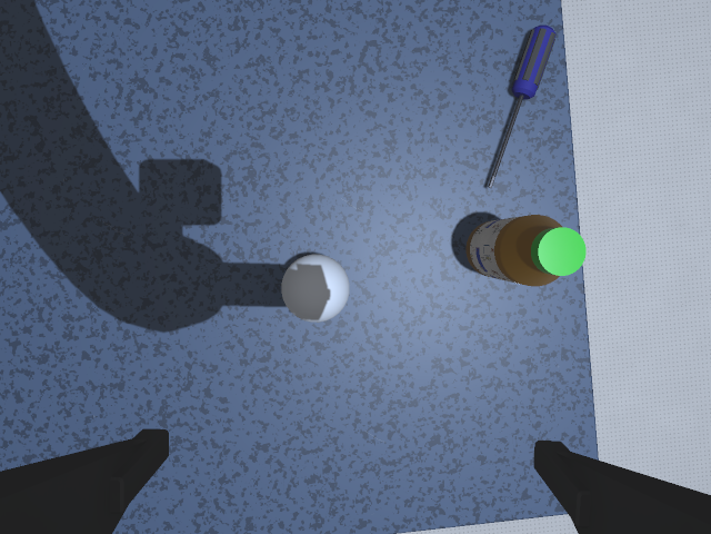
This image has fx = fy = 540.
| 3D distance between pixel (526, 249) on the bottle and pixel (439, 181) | 5.7 inches |
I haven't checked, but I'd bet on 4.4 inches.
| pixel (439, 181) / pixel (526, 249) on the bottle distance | 5.7 inches |
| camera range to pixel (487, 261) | 16.5 inches |
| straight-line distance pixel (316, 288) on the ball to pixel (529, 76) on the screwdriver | 10 inches |
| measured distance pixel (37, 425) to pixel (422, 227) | 15.1 inches |
